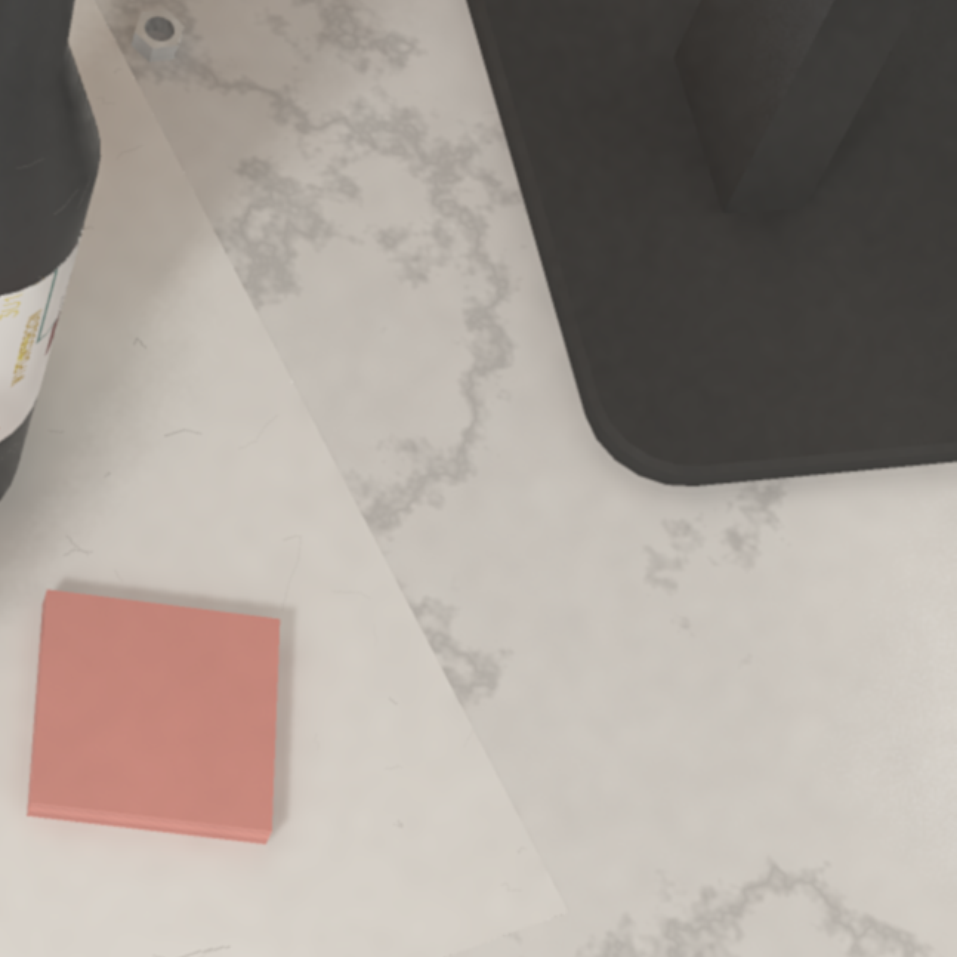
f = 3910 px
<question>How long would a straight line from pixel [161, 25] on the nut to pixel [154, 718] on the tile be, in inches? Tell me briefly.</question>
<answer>Close to 8.9 inches.</answer>
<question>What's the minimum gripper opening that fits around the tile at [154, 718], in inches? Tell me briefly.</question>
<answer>About 2.4 inches.</answer>
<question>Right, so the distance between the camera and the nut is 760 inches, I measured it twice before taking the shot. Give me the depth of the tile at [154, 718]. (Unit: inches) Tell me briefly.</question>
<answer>Somewhere near 39.4 inches.</answer>
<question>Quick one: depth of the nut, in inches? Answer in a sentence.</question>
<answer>It looks closer to 44 inches, so I'd double-check that 760 inches.</answer>
